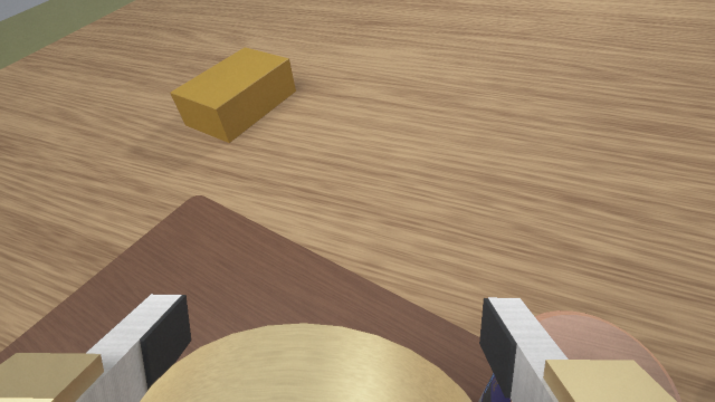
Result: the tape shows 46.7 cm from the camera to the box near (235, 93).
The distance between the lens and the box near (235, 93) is 46.7 cm.
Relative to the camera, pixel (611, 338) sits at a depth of 16.5 cm.
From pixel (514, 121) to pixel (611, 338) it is 35.6 cm.
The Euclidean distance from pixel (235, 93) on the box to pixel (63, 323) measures 29.1 cm.
